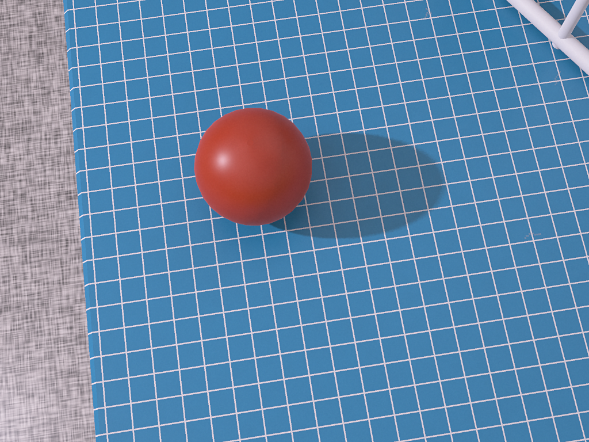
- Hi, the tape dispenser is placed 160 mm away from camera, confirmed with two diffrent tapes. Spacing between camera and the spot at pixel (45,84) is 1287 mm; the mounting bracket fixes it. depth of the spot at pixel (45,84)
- 1287 mm
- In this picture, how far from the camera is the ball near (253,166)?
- about 272 mm
